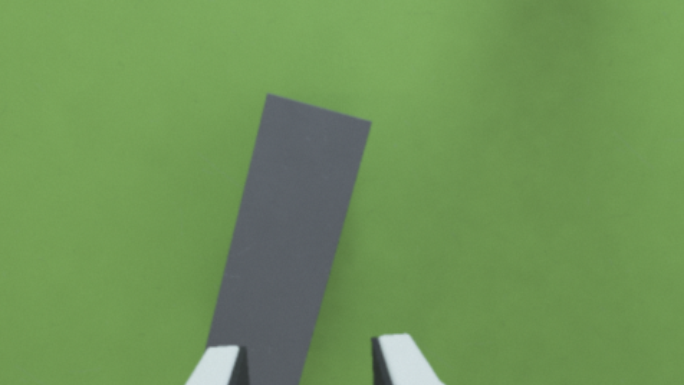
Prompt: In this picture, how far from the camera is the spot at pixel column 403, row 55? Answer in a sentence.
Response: The spot at pixel column 403, row 55 sits about 32.7 cm away.

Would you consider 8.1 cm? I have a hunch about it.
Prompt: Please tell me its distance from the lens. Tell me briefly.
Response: Depth: 32.7 cm.

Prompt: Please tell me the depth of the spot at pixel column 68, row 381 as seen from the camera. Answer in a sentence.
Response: It's about 34.4 cm away.

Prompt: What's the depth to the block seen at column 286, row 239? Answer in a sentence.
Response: The depth is 26 cm.

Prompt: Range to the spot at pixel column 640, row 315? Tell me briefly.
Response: About 36.6 cm.

